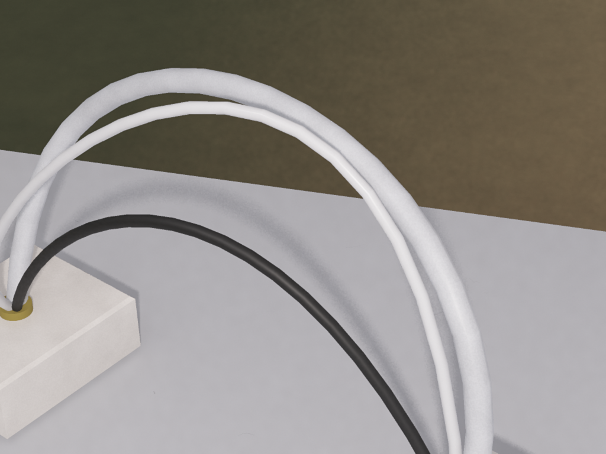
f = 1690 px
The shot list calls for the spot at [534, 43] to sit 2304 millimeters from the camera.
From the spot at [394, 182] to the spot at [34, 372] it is 274 millimeters.
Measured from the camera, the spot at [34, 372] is 904 millimeters away.
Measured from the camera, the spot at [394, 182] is 724 millimeters away.
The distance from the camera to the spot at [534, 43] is 2863 millimeters.
